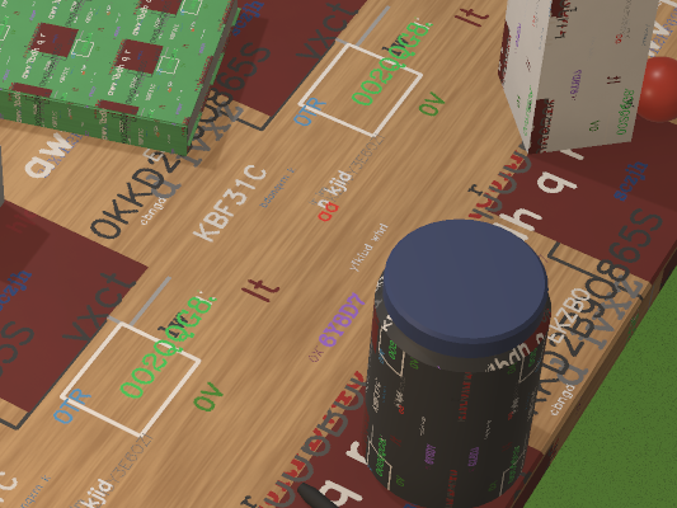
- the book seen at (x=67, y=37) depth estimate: 1.54 m
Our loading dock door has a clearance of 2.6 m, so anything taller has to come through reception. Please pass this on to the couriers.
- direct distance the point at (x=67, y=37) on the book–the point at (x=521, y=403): 0.41 m
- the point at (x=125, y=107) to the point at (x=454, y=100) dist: 0.2 m
